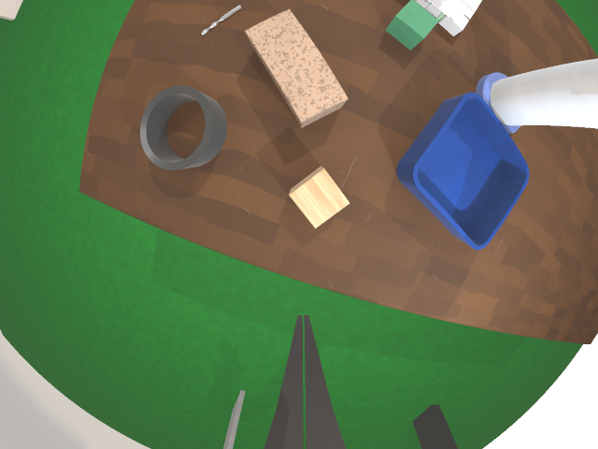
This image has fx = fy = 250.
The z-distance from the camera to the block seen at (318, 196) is 249mm.
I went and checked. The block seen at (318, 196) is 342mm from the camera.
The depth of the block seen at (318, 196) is 342mm.
